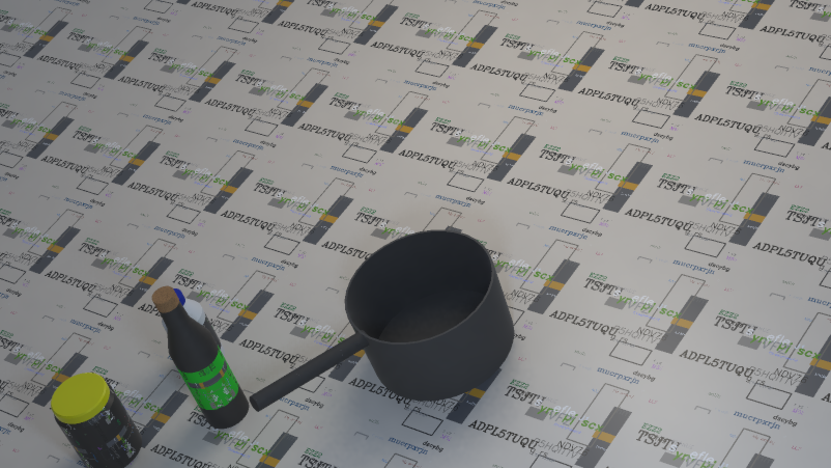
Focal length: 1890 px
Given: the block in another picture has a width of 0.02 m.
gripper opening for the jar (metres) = 0.08
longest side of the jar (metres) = 0.14
